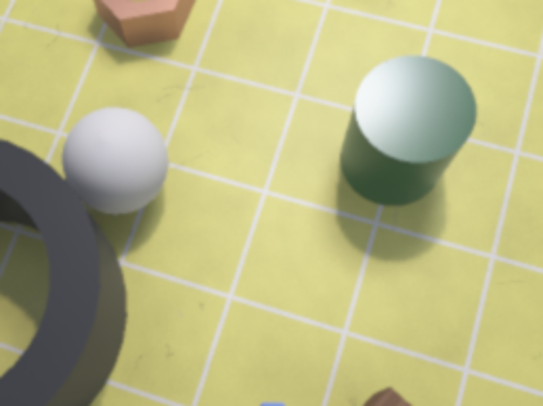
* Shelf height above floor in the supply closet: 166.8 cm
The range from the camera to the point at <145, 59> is 28.9 cm.
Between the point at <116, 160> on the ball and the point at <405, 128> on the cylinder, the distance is 9.9 cm.
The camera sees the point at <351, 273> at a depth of 25.8 cm.
